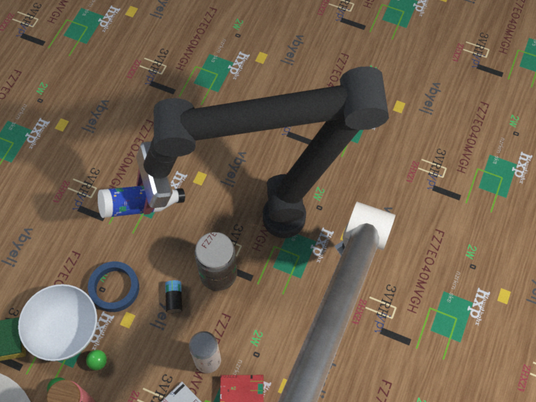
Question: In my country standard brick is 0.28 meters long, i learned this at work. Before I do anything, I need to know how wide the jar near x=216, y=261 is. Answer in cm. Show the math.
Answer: Distance ≈ 151.3 cm
Edges: (196, 264), (235, 258)
Apparent size = sqrt((235 - 196)^2 + (264 - 258)^2) = 39 px
Focal length ≈ 780 px
Physical size = distance * apparent size / focal length = 151.3 * 39 / 780 = 7.6 cm
